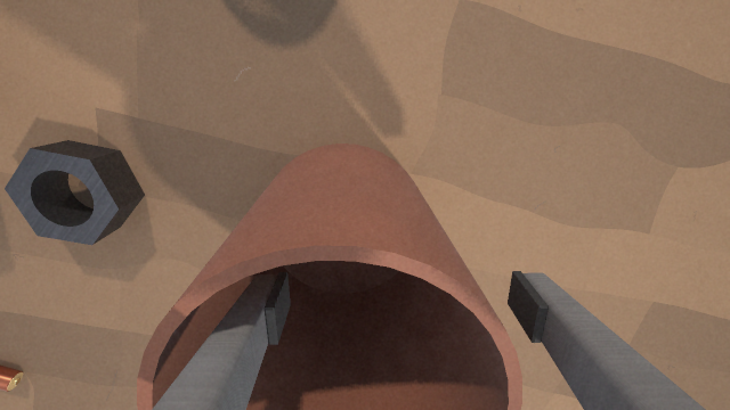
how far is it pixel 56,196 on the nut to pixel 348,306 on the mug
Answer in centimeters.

14.1 cm

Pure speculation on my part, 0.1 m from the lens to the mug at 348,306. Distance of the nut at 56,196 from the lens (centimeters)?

15.8 cm

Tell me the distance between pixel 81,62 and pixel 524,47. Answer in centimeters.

18.7 cm

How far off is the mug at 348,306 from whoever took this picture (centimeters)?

17.4 cm

